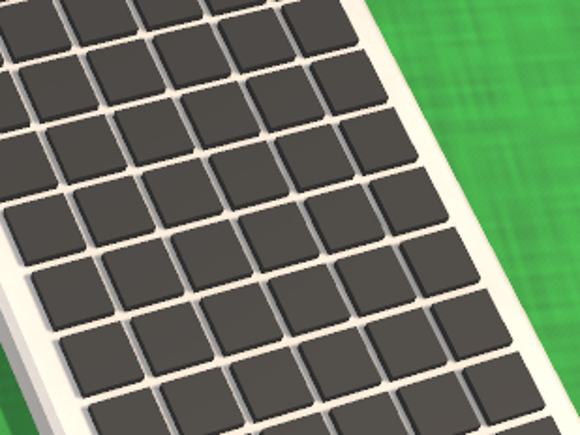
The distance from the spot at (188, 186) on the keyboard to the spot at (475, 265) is 0.077 metres.
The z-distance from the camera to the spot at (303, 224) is 0.706 metres.
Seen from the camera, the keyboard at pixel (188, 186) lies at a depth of 0.703 metres.
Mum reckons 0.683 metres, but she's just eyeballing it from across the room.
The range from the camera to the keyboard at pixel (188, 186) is 0.703 metres.
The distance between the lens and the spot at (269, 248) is 0.699 metres.
